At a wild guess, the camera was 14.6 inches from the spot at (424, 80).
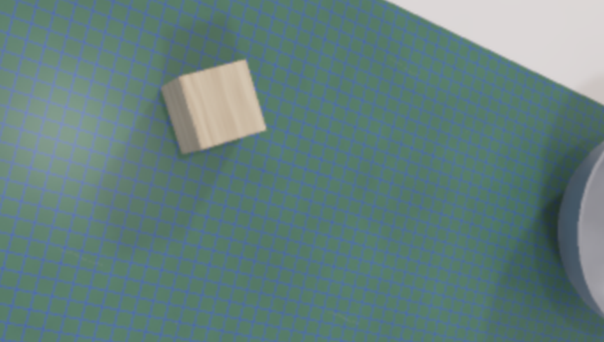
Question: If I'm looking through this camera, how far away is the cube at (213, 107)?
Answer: Around 13.2 inches.

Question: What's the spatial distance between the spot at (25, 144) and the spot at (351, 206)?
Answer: Around 7.3 inches.

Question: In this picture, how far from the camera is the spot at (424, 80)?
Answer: Around 17.1 inches.

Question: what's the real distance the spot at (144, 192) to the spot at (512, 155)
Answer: Around 9.9 inches.

